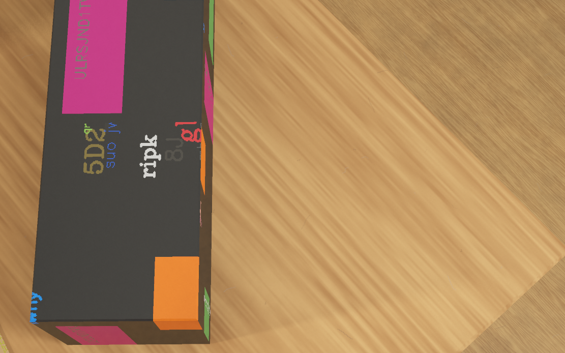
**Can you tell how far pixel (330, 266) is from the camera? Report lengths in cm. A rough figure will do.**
45cm

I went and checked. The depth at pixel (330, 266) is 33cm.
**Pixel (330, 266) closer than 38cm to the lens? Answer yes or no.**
Yes

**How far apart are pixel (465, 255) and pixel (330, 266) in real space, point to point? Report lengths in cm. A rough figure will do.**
5cm

